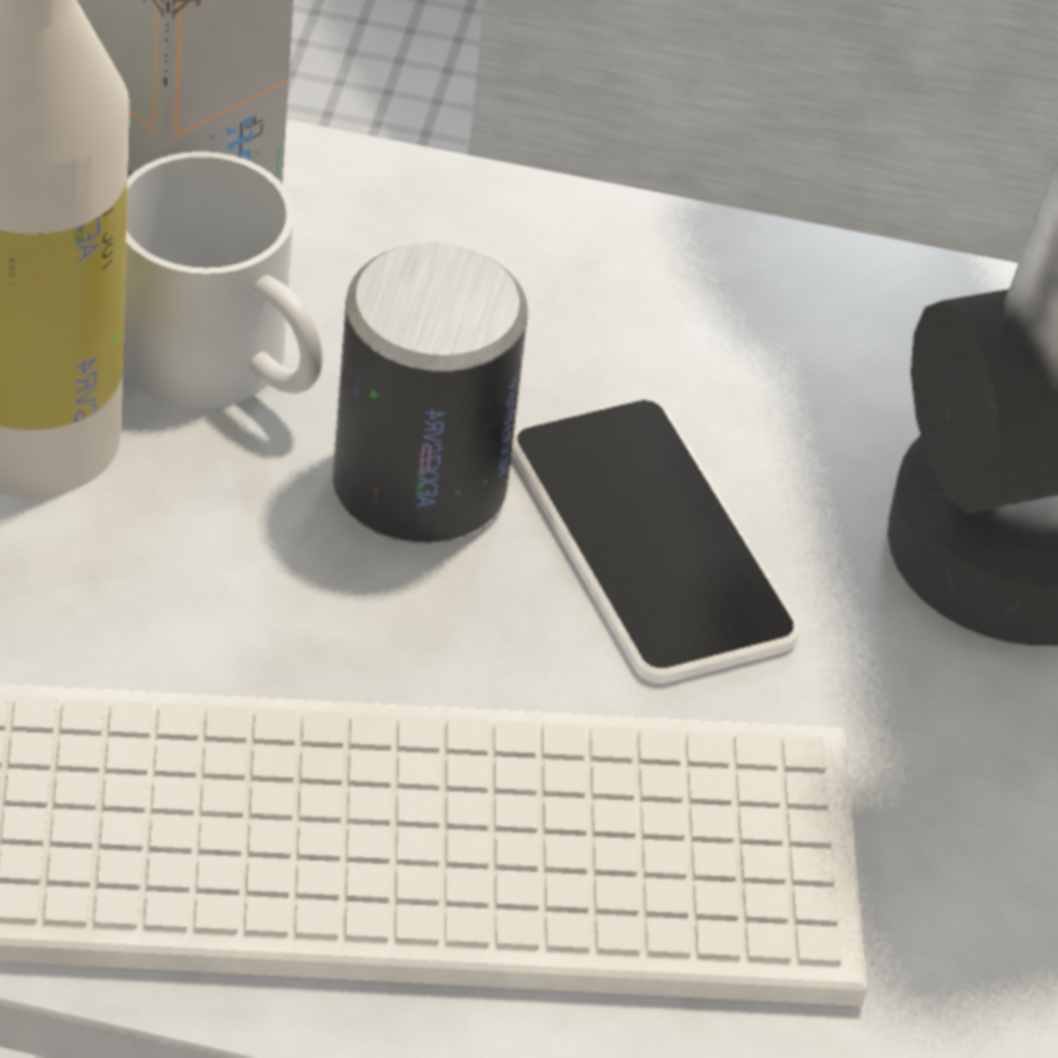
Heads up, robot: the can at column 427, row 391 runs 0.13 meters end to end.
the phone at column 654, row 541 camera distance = 1.81 meters.
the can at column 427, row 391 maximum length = 0.13 meters.
